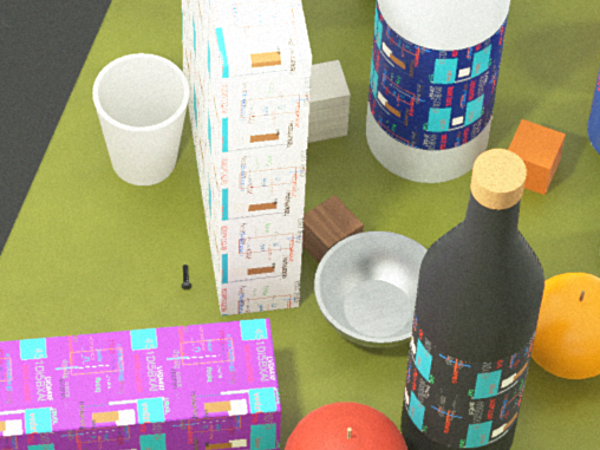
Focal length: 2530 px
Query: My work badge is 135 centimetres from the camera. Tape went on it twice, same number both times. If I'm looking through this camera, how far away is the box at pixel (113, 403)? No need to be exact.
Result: ~160 centimetres
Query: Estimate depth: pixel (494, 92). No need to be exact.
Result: ~174 centimetres
